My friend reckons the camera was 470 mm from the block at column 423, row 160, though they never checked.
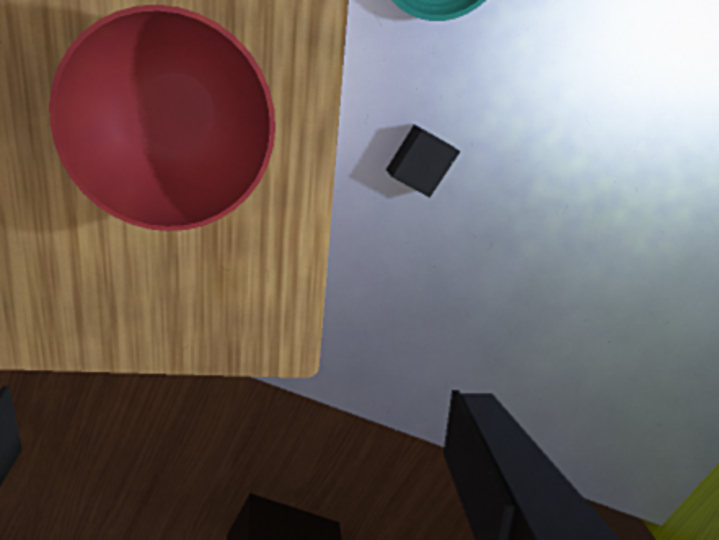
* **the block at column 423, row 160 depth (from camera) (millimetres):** 361
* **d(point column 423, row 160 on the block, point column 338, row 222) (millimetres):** 72
